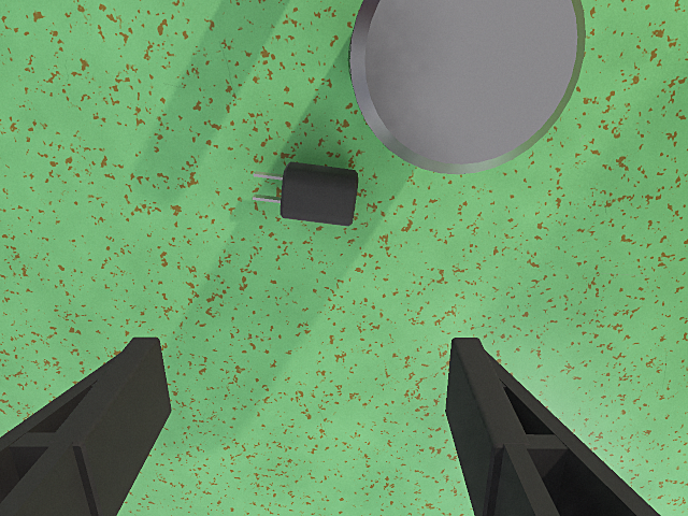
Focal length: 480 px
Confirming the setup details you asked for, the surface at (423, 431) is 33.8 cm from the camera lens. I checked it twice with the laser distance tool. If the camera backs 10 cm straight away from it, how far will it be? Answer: 43.8 cm
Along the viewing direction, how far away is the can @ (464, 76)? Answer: Roughly 13.3 cm
